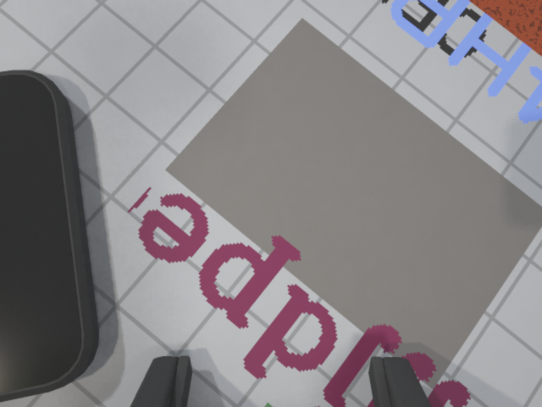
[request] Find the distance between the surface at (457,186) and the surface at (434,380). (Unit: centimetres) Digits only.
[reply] 4.9
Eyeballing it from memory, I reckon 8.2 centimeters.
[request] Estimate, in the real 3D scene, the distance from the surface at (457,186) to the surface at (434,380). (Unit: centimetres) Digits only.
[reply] 4.9
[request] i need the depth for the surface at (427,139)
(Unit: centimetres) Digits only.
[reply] 12.5
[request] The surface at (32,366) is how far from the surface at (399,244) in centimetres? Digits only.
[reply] 8.8
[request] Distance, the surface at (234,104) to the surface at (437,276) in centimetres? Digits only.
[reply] 6.7
